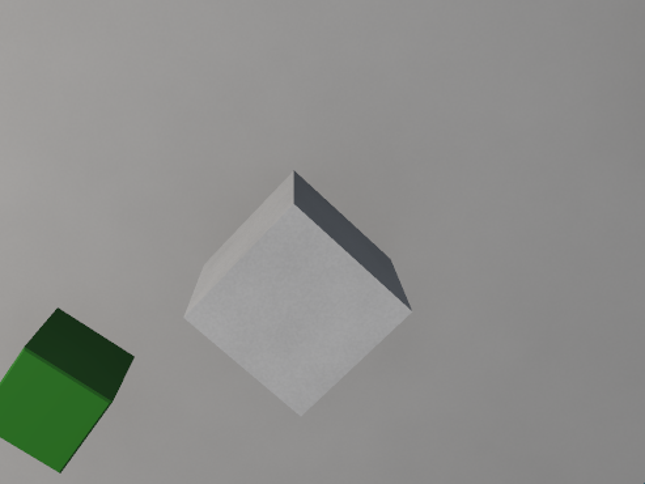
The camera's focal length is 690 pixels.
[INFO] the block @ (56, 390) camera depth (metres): 0.183
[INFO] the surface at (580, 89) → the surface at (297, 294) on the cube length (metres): 0.098
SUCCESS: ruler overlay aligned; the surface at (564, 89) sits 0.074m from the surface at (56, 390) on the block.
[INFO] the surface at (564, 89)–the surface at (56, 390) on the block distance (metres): 0.074
